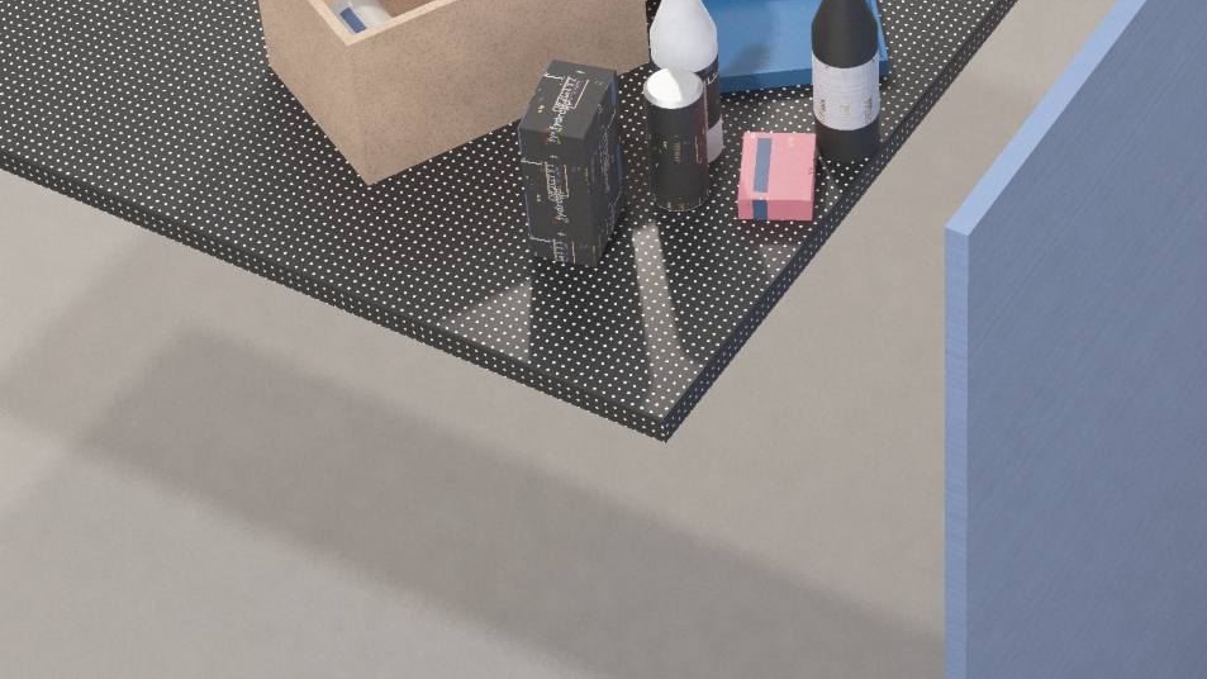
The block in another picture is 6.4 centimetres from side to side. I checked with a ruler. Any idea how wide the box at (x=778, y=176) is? approximately 7 centimetres
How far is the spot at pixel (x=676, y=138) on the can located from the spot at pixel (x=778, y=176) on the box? approximately 11 centimetres
